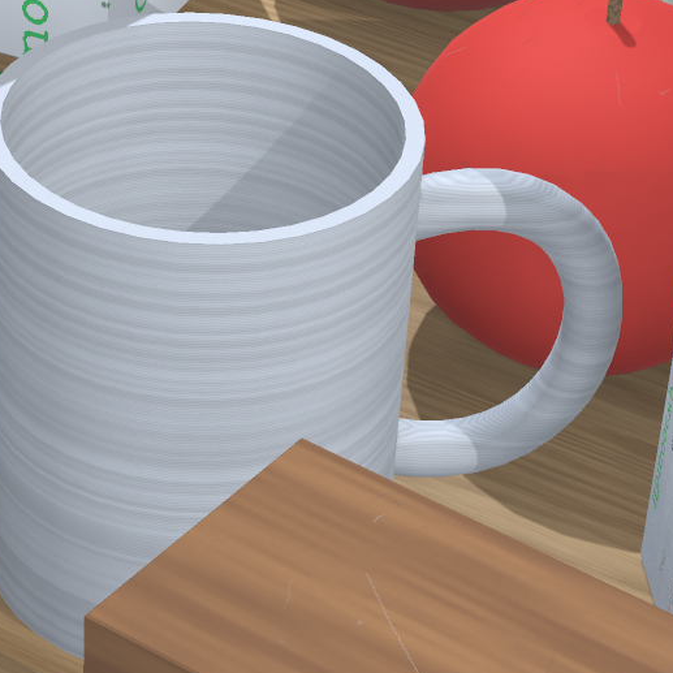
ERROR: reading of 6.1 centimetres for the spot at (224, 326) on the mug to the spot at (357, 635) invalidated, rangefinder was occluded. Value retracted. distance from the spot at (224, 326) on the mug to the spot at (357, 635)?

7.6 centimetres

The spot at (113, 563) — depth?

44.6 centimetres

